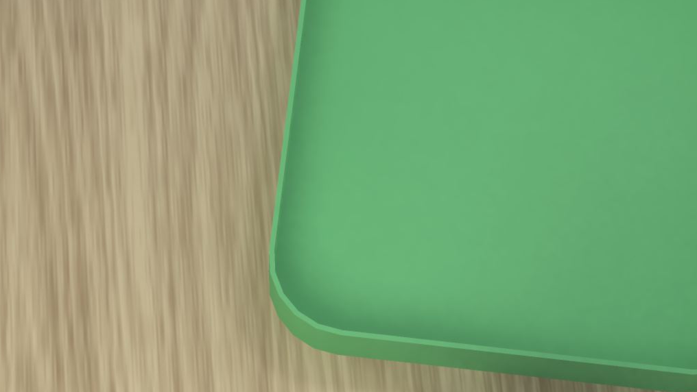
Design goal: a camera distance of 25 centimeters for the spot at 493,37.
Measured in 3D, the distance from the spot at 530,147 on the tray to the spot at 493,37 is 6 centimeters.
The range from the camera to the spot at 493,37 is 76 centimeters.
